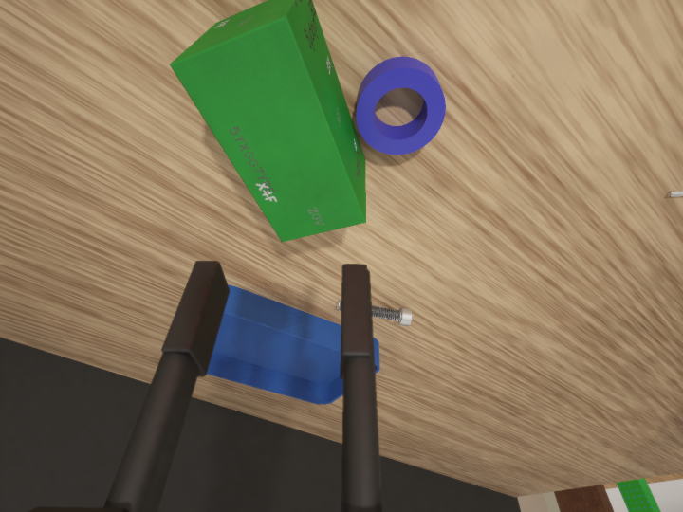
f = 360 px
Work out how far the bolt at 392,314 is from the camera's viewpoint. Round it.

37 centimetres

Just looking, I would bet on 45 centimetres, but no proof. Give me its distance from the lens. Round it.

37 centimetres

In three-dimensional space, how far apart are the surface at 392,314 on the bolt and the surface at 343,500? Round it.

30 centimetres

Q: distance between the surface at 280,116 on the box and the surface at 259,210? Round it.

14 centimetres

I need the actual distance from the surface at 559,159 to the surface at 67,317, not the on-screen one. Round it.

53 centimetres

